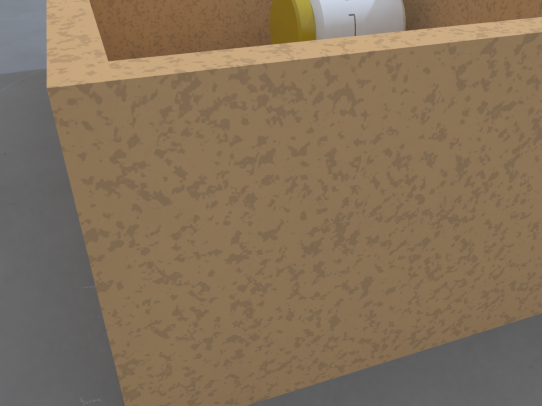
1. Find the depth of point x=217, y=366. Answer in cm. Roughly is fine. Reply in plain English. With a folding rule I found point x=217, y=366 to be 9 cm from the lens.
That's 9 cm.
